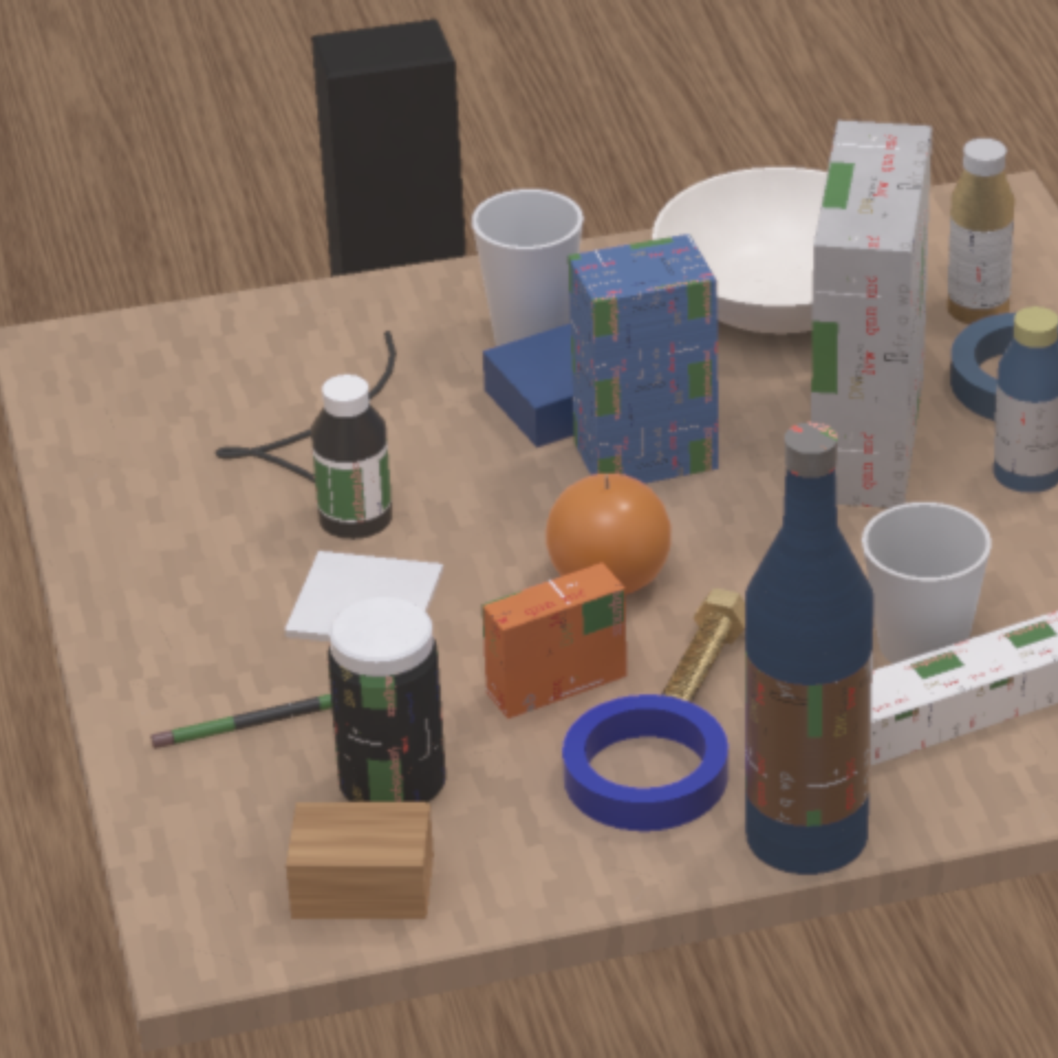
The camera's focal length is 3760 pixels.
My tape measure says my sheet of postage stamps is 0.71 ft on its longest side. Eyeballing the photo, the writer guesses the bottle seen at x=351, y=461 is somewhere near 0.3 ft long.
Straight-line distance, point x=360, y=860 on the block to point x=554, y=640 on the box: 0.7 ft.
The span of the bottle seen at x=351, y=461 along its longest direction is 0.4 ft.
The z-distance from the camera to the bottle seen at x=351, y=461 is 8.2 ft.
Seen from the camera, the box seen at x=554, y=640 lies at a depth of 7.8 ft.
